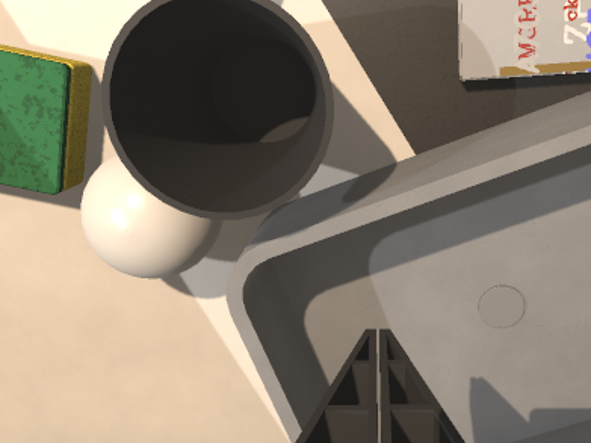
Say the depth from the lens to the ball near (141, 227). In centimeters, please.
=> 26.3 cm
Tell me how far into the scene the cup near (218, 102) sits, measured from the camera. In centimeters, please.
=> 30.5 cm
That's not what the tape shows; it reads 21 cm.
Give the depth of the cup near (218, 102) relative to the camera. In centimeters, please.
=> 21 cm
